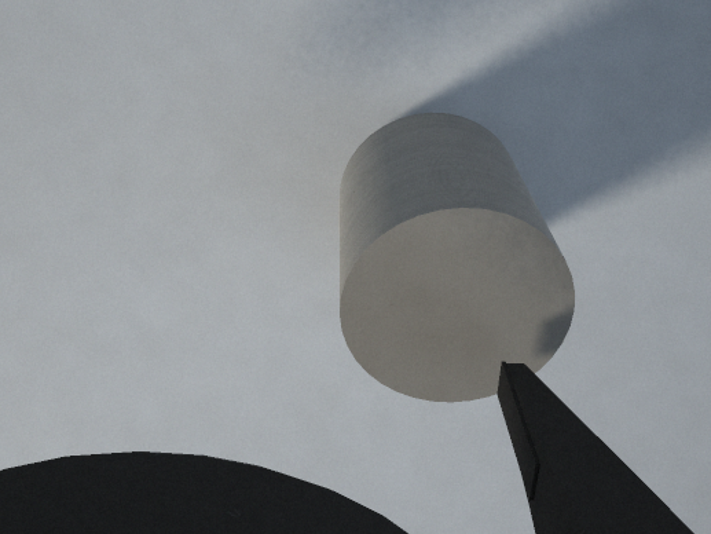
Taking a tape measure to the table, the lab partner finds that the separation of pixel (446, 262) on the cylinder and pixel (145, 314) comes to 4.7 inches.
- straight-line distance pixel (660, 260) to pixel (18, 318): 8.1 inches
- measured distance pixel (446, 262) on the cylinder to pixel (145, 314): 4.7 inches
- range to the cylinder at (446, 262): 6.5 inches
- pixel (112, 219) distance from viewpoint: 8.8 inches
